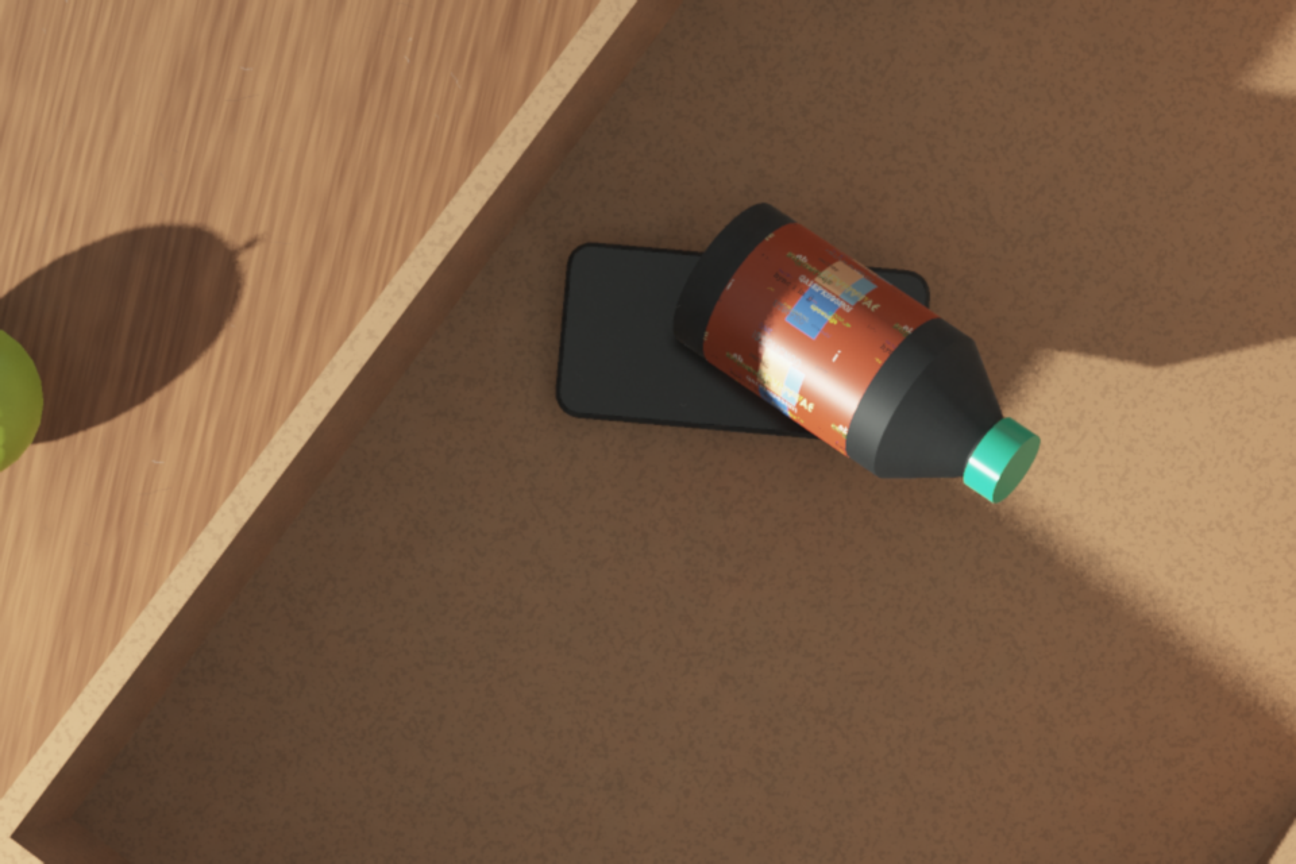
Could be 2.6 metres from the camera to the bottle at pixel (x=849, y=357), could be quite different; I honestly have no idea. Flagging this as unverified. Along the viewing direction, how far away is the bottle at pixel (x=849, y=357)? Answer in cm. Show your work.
Real size ≈ 6.2 cm
Edges: (817, 434), (908, 297)
Size in the image = √((908 − 817)² + (434 − 297)²) = 164 px
Focal length ≈ 4480 px
Depth = focal length × real size ÷ size in the image = 4480 × 6.2 ÷ 164 = 169.4 cm
